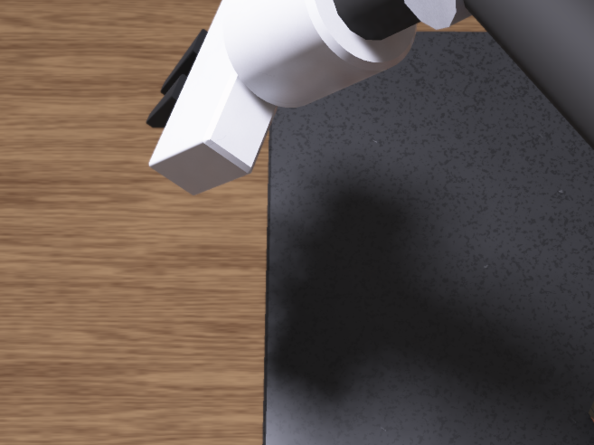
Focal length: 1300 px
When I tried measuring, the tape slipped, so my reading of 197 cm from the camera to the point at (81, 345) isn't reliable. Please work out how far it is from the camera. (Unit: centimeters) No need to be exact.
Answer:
179 cm
